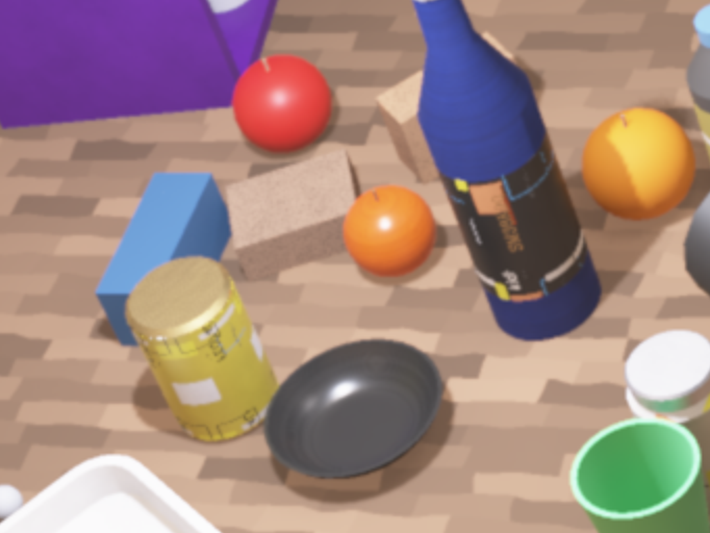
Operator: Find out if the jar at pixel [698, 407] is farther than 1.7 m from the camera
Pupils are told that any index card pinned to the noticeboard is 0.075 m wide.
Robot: Yes.
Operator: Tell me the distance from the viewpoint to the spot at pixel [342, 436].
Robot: 2.2 m.
